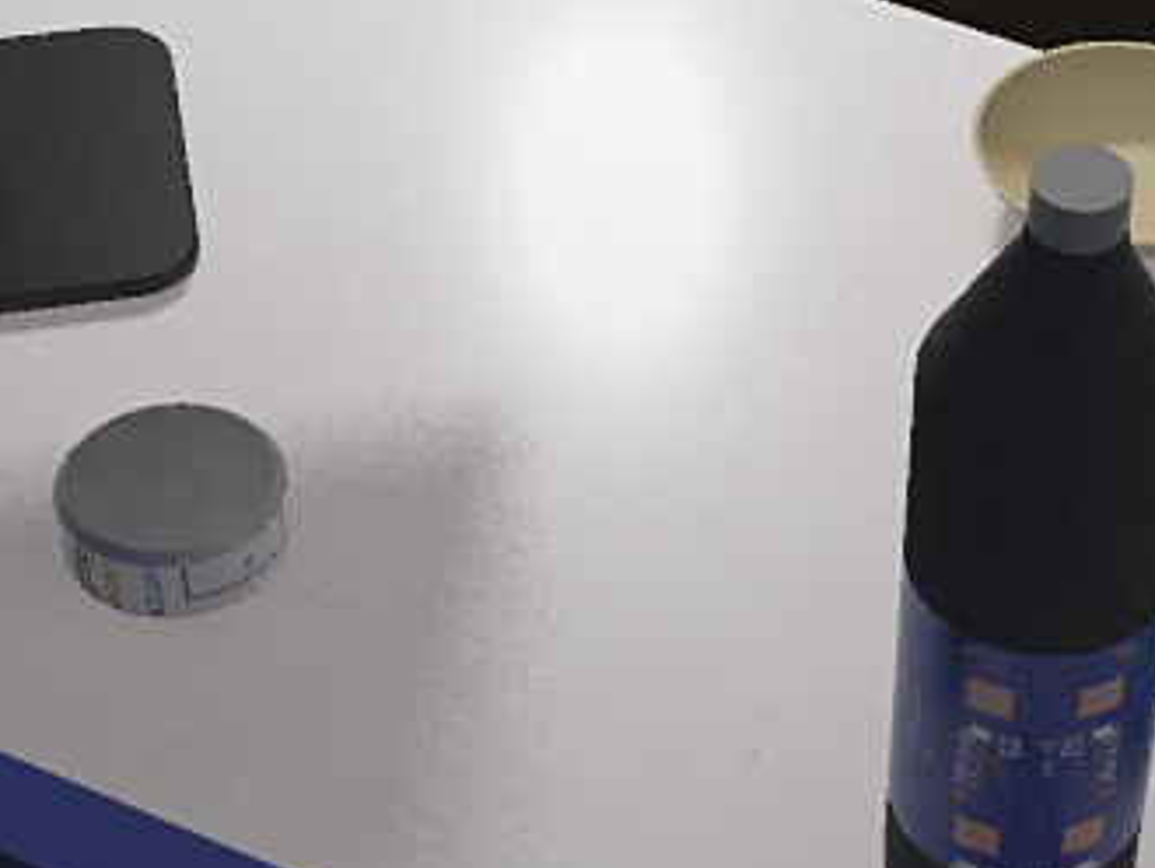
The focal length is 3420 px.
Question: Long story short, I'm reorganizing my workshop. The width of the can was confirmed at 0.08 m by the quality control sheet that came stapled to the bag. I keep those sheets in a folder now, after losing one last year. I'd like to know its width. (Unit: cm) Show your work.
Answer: Physical size = 8.0 cm (given)
So the width is 8.0 cm.
